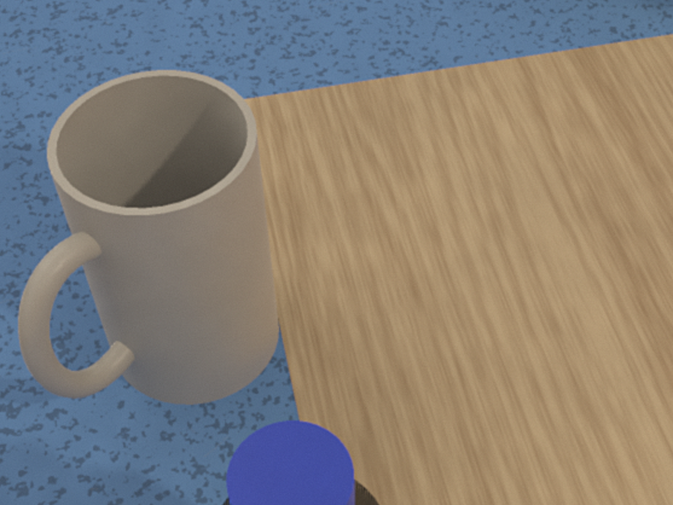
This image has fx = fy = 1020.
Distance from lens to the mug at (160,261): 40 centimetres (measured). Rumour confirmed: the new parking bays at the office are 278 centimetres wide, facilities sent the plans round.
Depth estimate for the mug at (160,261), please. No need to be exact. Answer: From what you told me, 40 centimetres.
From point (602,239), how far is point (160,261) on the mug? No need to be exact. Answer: Straight line: 25 centimetres.
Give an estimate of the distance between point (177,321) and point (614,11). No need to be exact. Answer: It comes to 39 centimetres.
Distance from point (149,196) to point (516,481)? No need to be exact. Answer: Straight line: 21 centimetres.
